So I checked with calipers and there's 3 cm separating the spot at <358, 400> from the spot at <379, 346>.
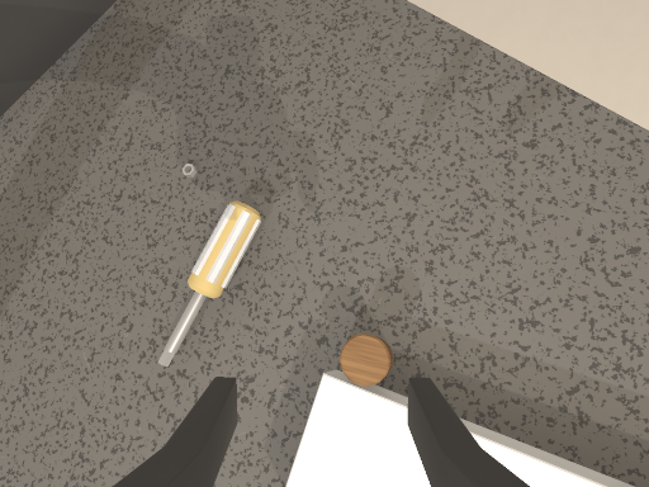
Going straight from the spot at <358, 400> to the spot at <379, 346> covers 3 cm.
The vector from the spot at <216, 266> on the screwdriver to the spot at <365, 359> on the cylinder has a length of 12 cm.
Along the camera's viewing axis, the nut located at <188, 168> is 31 cm out.
